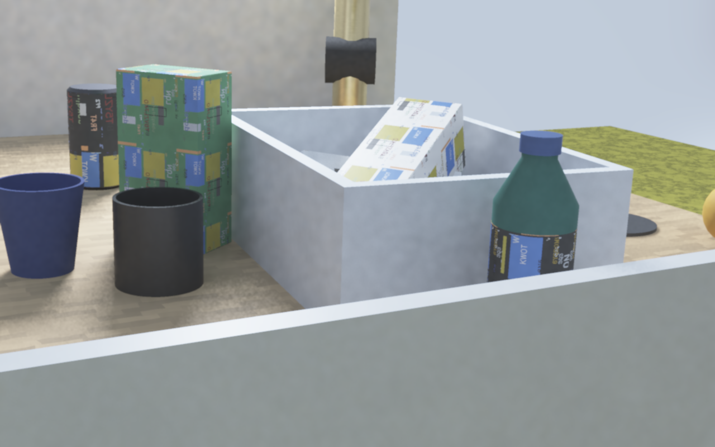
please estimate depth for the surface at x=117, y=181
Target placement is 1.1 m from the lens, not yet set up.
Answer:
1.196 m.
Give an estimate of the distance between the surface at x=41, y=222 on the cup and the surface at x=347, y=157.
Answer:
roughly 0.284 m
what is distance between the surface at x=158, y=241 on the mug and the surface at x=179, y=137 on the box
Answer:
Approximately 0.142 m.
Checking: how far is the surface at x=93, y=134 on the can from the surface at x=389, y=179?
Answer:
Just about 0.456 m.
